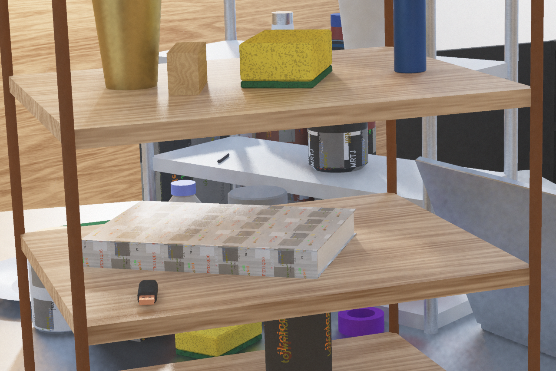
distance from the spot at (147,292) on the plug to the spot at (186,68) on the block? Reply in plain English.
Looks like 0.195 meters.
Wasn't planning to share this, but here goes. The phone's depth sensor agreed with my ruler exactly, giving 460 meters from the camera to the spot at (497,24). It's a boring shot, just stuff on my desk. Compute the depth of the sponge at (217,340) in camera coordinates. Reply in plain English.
Somewhere near 1.505 meters.
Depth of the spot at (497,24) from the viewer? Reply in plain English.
It looks closer to 5.187 meters, so I'd double-check that 460 meters.
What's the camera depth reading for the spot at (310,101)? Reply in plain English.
Roughly 1.155 meters.
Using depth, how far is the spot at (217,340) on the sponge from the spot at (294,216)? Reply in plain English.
Estimated: 0.242 meters.
